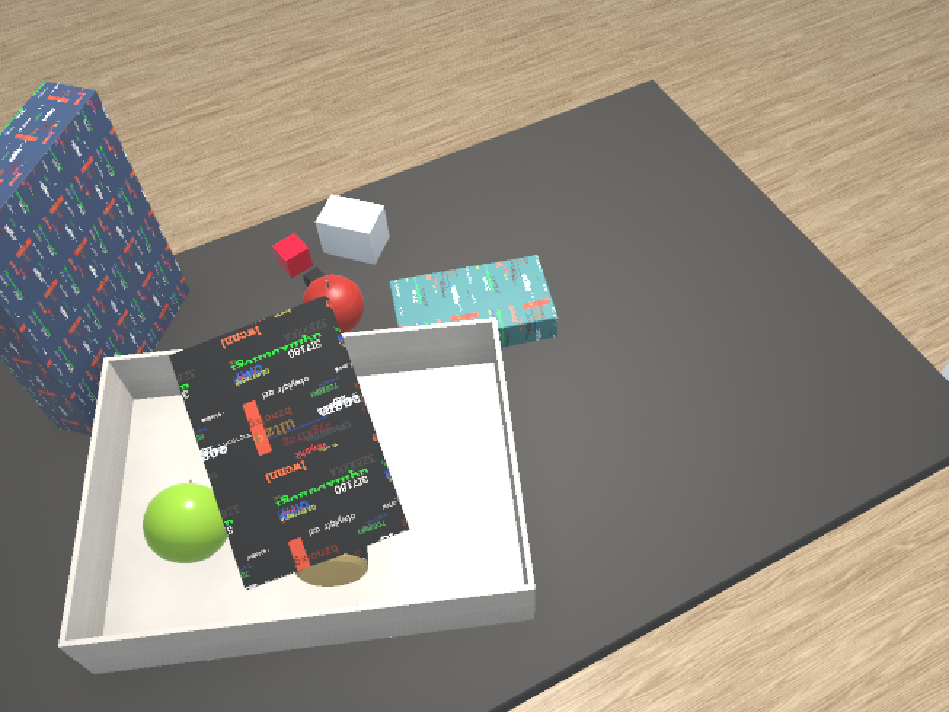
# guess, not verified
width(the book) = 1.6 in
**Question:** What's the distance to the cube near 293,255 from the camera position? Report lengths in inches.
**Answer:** about 41.4 in

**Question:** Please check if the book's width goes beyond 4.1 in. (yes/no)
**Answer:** yes

